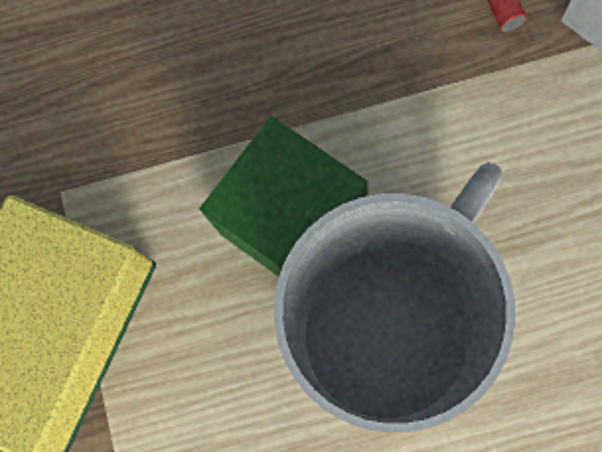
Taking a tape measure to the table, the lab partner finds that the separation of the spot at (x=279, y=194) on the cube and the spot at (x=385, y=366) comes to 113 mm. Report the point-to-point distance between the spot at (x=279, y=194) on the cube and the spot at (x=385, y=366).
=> 113 mm, going by the figure you gave.
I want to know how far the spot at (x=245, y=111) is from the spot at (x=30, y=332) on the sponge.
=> 176 mm
